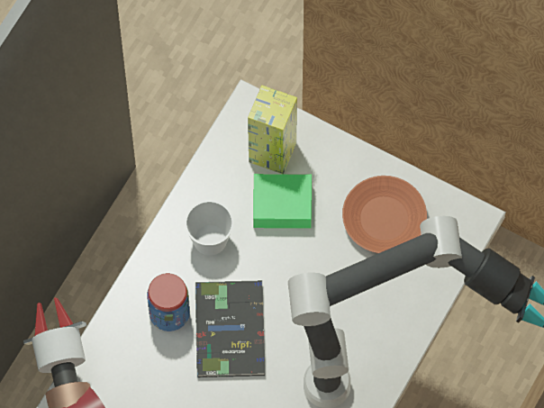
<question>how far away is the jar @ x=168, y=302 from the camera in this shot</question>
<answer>Maybe 5 m.</answer>
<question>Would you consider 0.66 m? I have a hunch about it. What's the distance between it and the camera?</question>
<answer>Its depth is about 5 m.</answer>
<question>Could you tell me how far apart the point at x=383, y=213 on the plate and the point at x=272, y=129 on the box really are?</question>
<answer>Roughly 0.27 m in a straight line.</answer>
